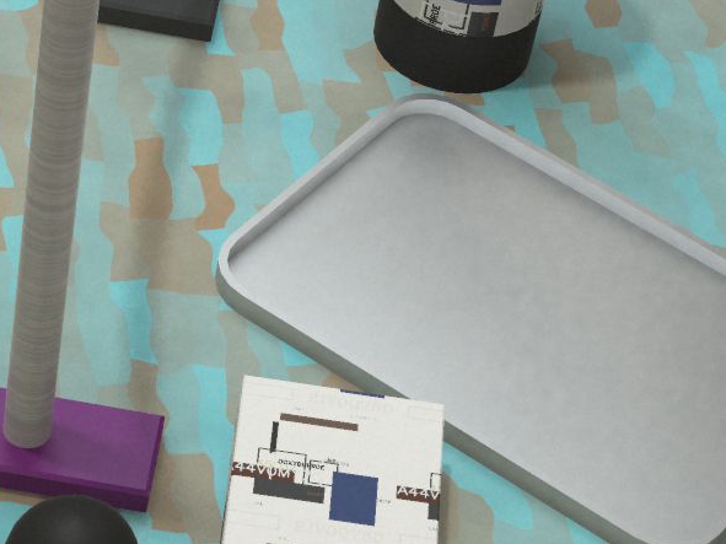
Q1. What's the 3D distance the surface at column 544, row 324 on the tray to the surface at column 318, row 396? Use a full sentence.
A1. Measured in 3D, the distance from the surface at column 544, row 324 on the tray to the surface at column 318, row 396 is 0.159 meters.

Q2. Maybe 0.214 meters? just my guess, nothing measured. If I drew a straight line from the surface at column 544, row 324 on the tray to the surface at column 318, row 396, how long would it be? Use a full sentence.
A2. The direct distance between the surface at column 544, row 324 on the tray and the surface at column 318, row 396 works out to 0.159 meters.

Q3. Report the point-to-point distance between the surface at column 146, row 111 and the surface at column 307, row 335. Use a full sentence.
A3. Measured point to point, the surface at column 146, row 111 and the surface at column 307, row 335 are 0.187 meters apart.

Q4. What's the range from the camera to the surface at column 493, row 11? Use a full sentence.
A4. The surface at column 493, row 11 sits 1.513 meters from the camera.

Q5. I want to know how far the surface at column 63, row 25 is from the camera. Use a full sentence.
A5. The camera sees the surface at column 63, row 25 at a depth of 1.13 meters.

